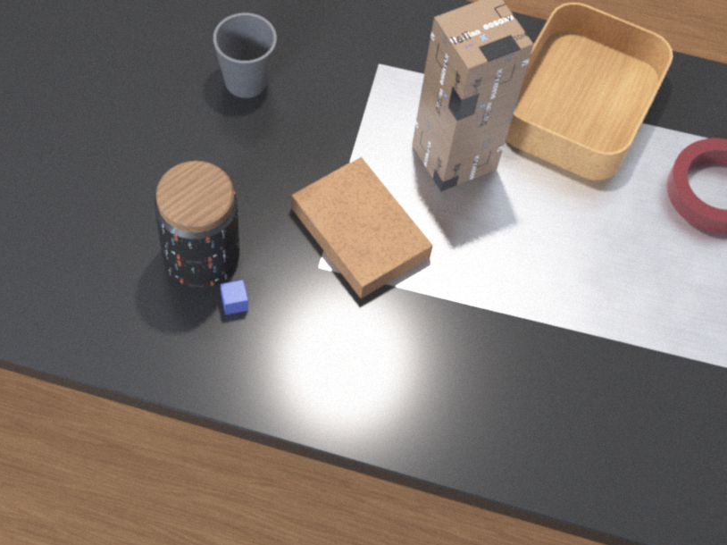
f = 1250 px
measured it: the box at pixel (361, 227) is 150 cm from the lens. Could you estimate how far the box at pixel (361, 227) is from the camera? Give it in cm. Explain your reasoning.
Distance = 150.0 cm, as given
So the depth is 150.0 cm.
